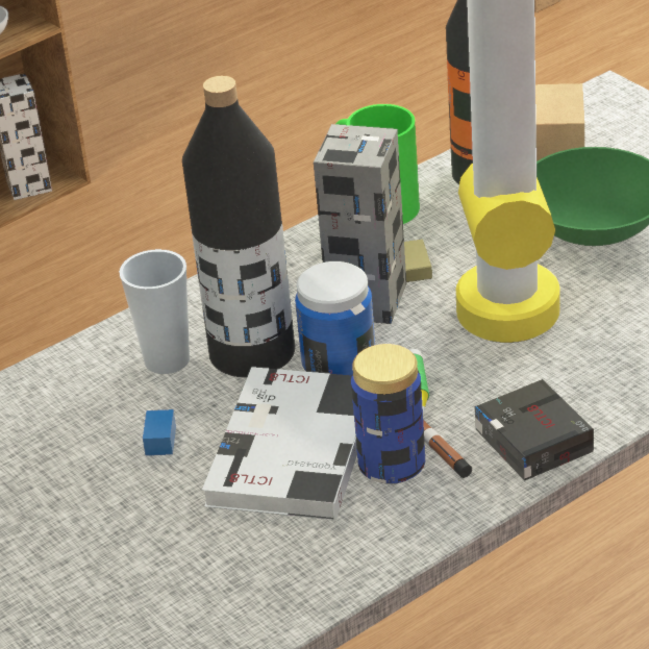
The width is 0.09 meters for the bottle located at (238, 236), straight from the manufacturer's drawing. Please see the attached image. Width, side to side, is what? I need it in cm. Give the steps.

Real span ≈ 9.0 cm, as given
There's nothing to calculate: the width is 9.0 cm.
